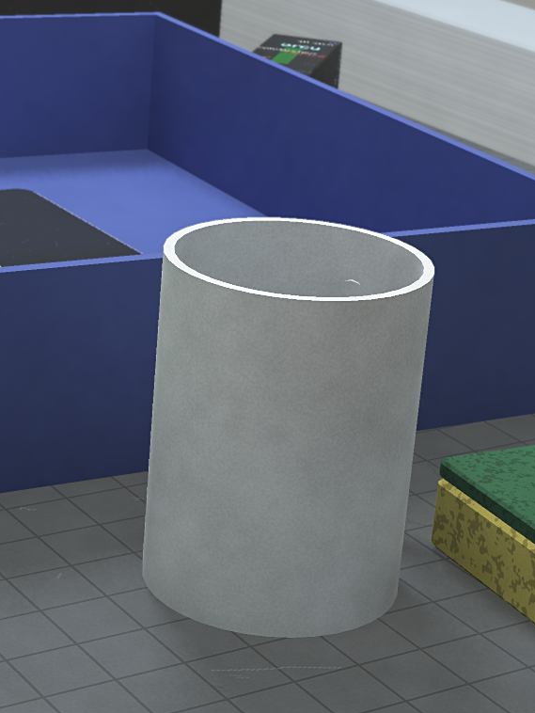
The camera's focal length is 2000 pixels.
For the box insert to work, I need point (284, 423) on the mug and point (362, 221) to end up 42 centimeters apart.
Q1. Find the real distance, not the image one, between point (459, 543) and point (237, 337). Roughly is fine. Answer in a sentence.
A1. The Euclidean distance from point (459, 543) to point (237, 337) measures 12 centimeters.

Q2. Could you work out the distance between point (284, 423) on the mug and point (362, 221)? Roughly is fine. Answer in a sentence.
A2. From point (284, 423) on the mug to point (362, 221) it is 35 centimeters.

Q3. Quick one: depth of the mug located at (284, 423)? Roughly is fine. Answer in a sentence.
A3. Along the camera's viewing axis, the mug located at (284, 423) is 55 centimeters out.

